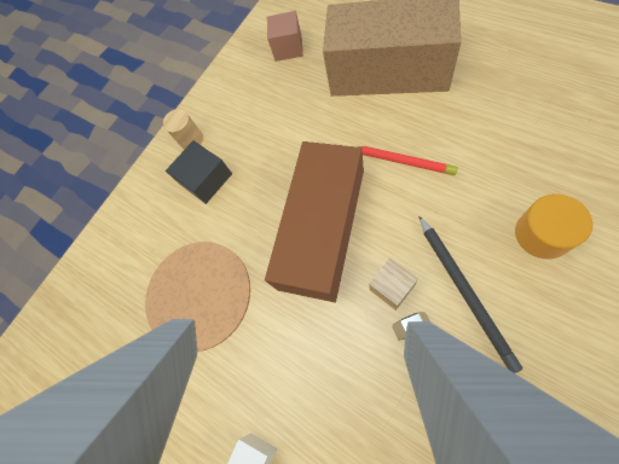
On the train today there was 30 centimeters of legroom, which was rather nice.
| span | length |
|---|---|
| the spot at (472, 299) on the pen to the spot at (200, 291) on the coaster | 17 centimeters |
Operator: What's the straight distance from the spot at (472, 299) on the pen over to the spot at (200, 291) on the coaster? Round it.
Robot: 17 centimeters
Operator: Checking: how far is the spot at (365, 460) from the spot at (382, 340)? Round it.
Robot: 6 centimeters
